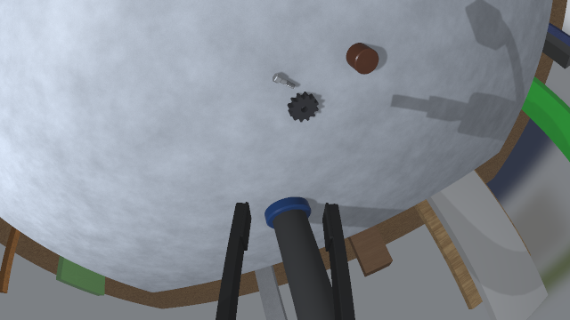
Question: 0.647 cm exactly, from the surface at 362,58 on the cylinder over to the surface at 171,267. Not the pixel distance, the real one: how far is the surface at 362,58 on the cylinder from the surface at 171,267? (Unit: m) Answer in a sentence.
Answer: It looks closer to 0.647m, so I'd double-check that 0.647 cm.

